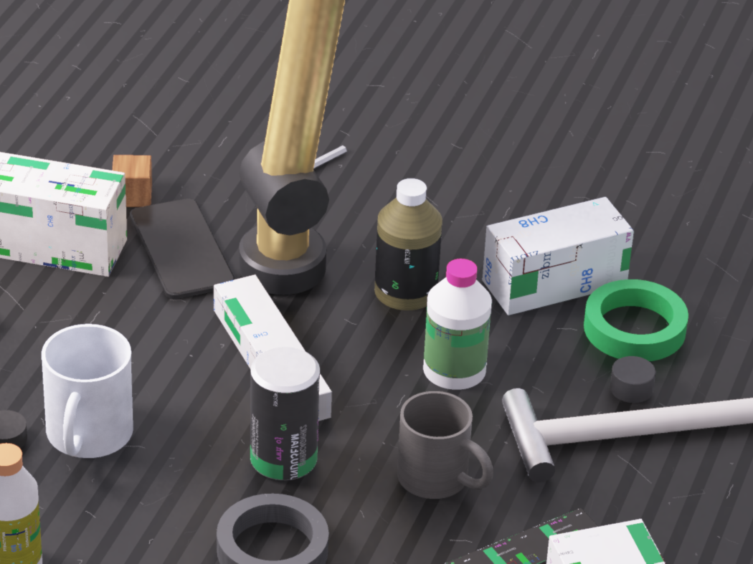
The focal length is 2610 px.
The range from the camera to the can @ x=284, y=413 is 248 cm.
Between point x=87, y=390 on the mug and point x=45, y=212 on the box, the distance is 31 cm.
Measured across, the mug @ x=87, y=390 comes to 8 cm.
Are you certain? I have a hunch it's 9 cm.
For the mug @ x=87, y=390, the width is 8 cm.
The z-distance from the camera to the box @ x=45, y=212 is 275 cm.
